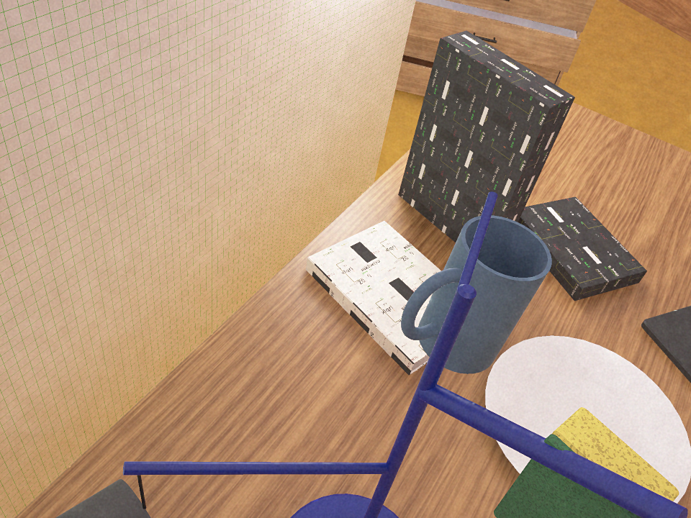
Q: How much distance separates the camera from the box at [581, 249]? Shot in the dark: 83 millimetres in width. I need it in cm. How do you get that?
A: Physical size ≈ 18.3 cm
Opposite edges: (533, 205), (614, 289)
Apparent size = √((614 - 533)² + (289 - 205)²) = 117 px
Focal length ≈ 640 px
Distance from the camera = focal length · physical size / apparent size = 640 · 18.3 / 117 = 100.1 cm
